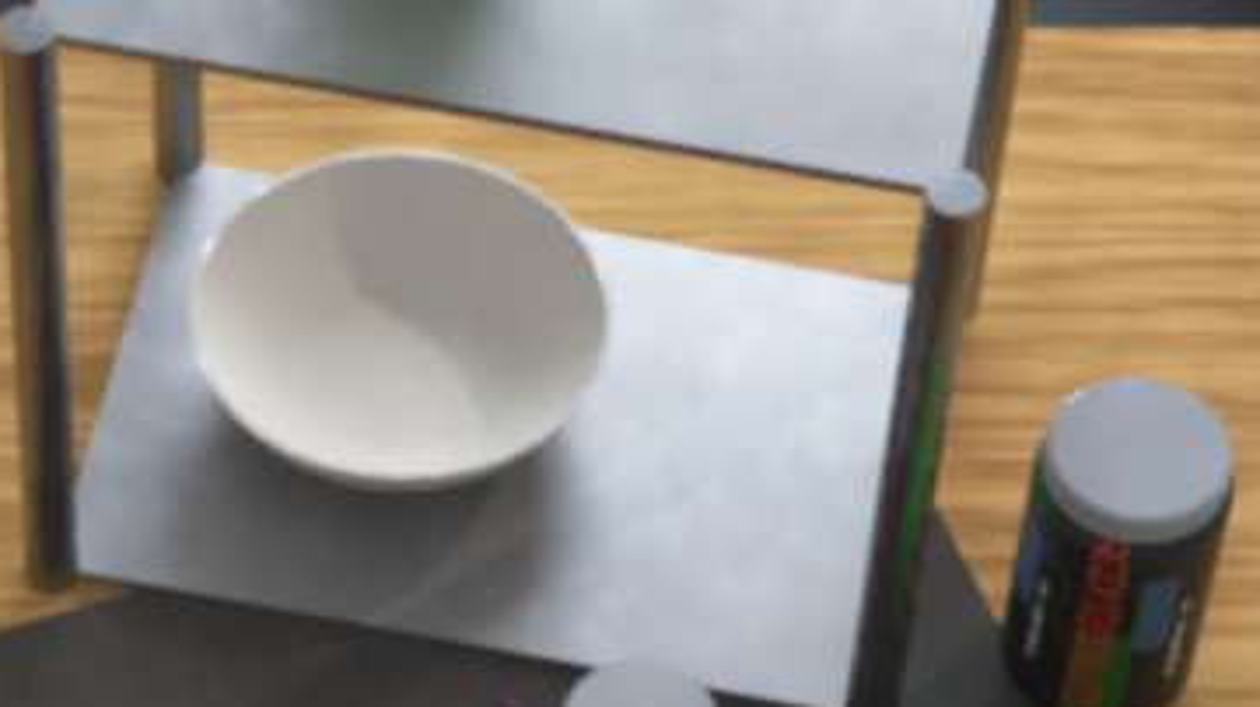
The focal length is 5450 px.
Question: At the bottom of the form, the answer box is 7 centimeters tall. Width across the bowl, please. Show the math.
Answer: Depth: about 222.2 cm
Edge pixels: (190, 320), (610, 320)
Span in the image = 610 - 190 = 420 px
True span = depth * span in the image / focal length = 222.2 * 420 / 5450 = 17.1 cm
